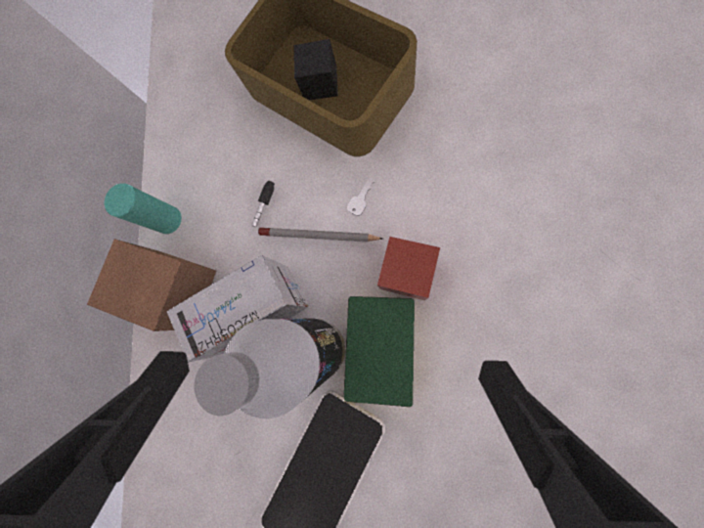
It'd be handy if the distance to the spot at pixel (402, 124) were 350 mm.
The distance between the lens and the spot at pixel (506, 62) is 368 mm.
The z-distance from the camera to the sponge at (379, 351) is 307 mm.
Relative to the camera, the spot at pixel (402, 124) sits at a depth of 375 mm.
